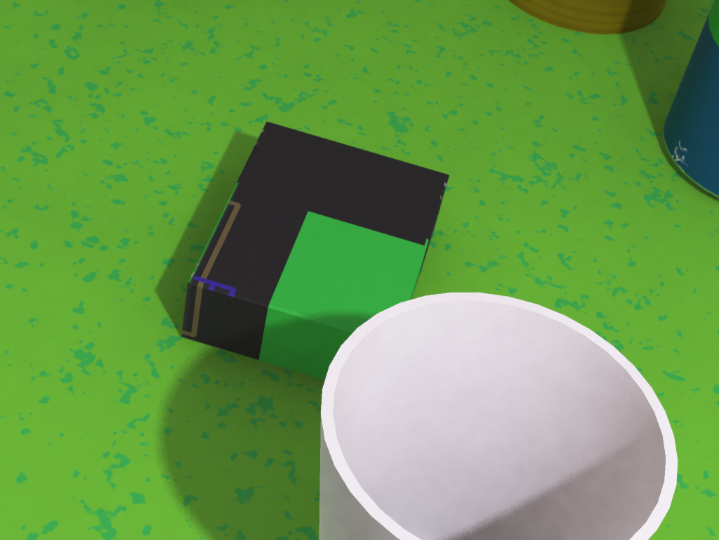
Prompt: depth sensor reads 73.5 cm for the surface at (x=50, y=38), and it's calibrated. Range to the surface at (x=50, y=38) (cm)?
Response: The distance between the lens and the surface at (x=50, y=38) is 73.5 cm.

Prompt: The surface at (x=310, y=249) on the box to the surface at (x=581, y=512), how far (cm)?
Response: Straight-line distance, the surface at (x=310, y=249) on the box to the surface at (x=581, y=512): 17.4 cm.

